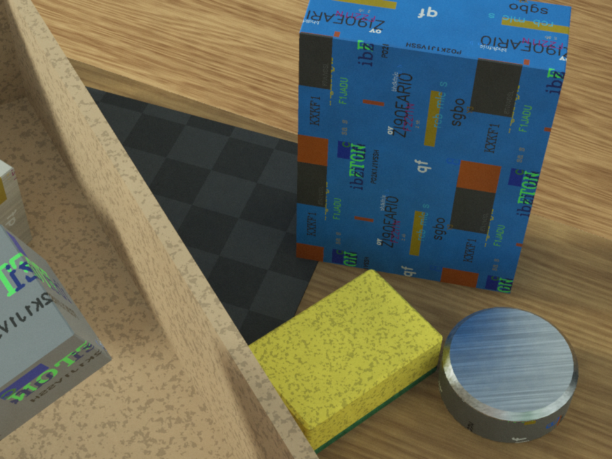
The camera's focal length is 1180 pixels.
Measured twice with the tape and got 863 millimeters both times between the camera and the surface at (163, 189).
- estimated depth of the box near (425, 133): 706 millimeters.
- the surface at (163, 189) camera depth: 863 millimeters.
